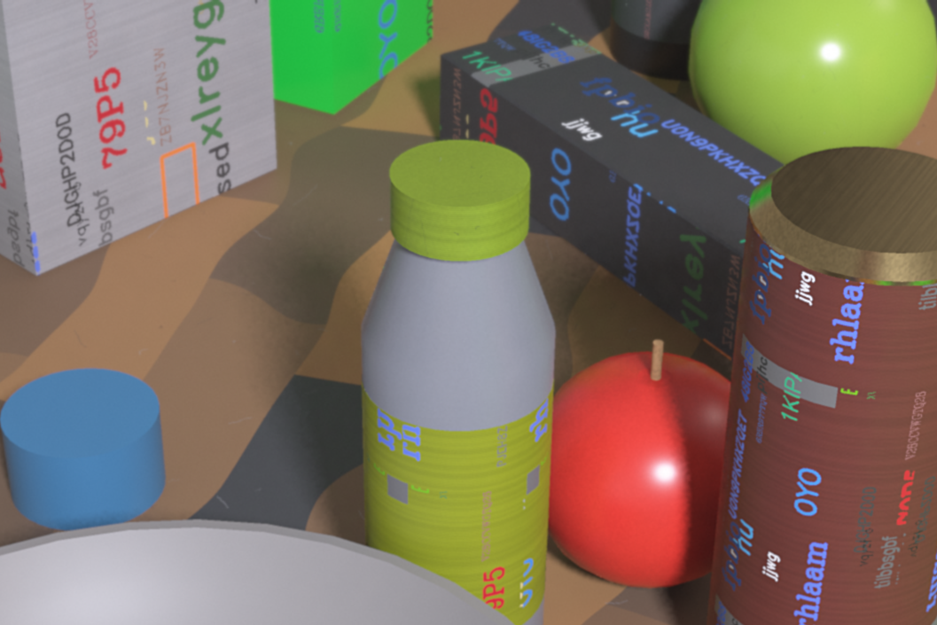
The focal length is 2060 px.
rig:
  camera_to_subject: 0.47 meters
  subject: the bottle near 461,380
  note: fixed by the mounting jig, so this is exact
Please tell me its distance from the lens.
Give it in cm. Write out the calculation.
Distance = 47.0 cm (your figure)
No estimate is needed, so the answer is 47.0 cm.
